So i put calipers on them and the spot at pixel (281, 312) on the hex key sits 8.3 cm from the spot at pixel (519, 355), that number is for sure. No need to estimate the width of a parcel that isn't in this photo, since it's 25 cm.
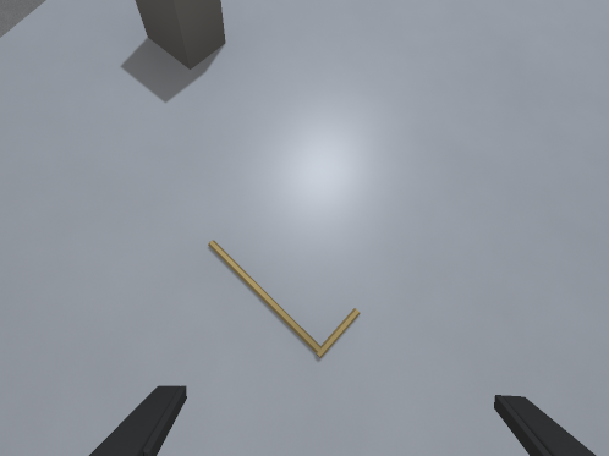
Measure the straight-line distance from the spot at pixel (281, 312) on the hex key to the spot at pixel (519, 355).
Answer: 8.3 cm
